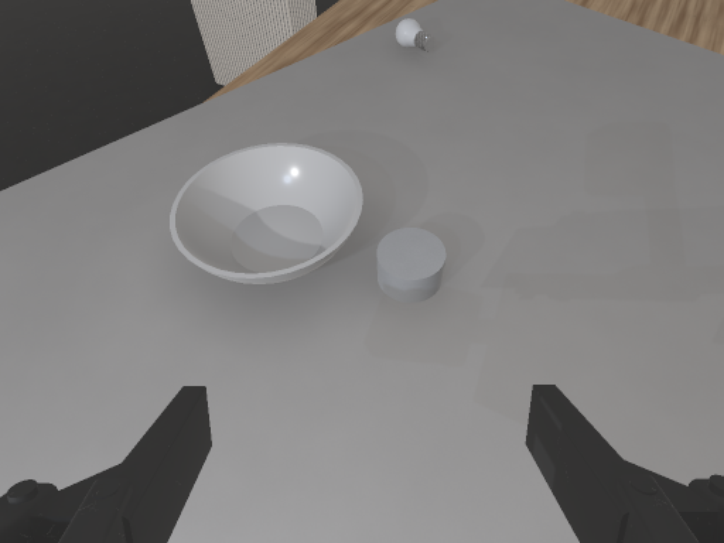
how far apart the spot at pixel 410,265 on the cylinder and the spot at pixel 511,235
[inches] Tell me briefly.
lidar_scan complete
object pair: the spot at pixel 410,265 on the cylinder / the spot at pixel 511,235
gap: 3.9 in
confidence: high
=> Based on your figure, 3.9 in.
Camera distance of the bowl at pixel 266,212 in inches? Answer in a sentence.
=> That's 14.8 in.
